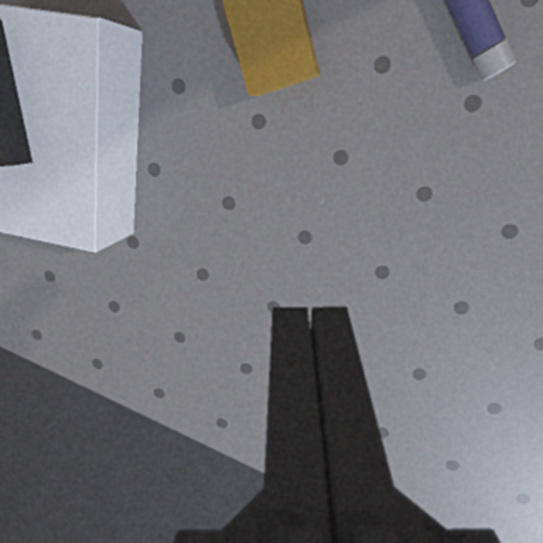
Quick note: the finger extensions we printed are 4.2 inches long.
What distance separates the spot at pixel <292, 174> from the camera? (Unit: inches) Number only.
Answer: 11.8
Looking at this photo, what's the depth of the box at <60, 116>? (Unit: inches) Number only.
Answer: 10.4
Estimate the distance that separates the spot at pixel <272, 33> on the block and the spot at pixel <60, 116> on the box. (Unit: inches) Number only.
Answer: 4.8
